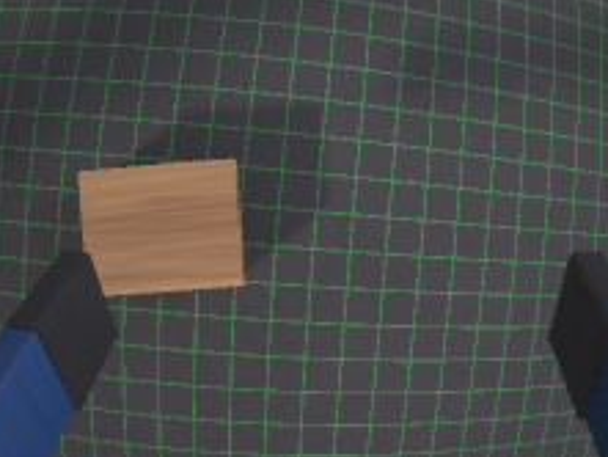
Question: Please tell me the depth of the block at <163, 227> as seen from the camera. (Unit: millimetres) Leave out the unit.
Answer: 202

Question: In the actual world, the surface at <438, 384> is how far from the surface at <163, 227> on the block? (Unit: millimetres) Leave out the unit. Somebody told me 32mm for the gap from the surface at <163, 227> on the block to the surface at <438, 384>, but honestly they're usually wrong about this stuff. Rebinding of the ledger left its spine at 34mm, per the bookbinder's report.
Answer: 164

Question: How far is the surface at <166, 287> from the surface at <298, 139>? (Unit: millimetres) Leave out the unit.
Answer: 97

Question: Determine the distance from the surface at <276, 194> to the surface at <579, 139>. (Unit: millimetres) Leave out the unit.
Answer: 175

